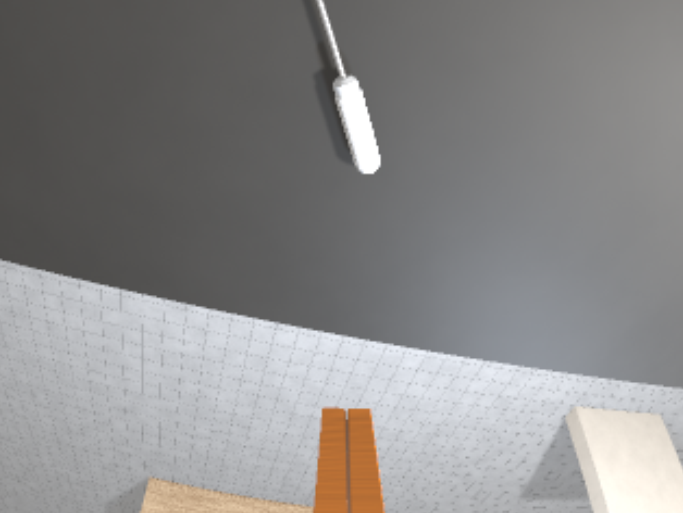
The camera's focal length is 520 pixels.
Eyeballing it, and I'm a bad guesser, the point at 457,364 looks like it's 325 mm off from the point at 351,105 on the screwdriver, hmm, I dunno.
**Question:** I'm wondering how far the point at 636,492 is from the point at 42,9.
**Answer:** 1753 mm

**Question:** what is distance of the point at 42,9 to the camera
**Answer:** 253 mm

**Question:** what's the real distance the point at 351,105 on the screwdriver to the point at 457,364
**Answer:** 1243 mm

